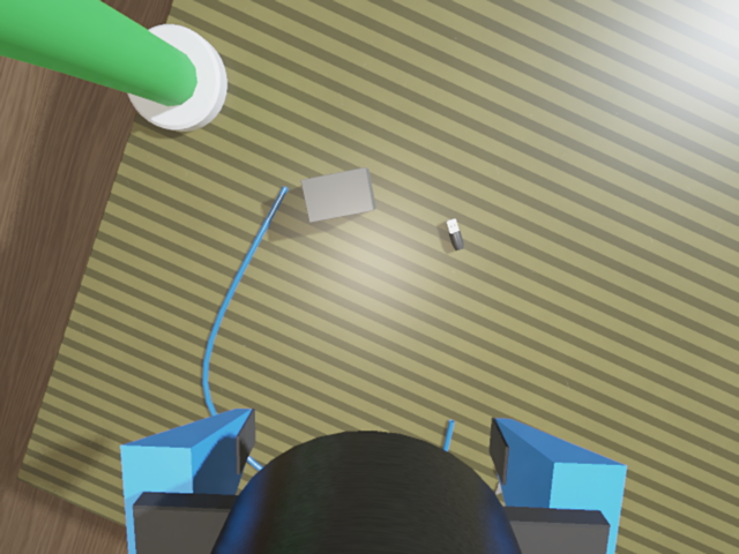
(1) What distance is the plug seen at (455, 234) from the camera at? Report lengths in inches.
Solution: about 17.4 in
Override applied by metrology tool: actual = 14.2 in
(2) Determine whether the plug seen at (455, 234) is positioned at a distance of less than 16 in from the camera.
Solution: yes
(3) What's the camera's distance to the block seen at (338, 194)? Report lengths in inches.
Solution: about 13 in
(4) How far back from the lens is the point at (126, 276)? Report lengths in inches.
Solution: about 15.5 in
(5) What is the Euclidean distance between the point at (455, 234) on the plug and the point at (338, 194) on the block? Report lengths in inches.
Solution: about 3.8 in
